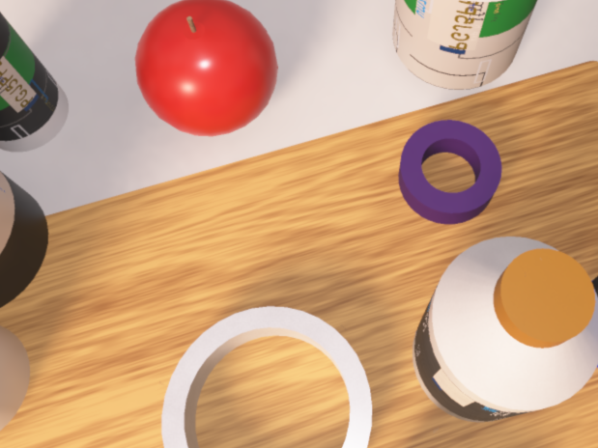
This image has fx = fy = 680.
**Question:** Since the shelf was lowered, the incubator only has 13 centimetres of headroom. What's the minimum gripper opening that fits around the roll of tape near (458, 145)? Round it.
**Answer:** 5 centimetres.

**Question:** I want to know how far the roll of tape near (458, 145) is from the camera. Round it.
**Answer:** 38 centimetres.

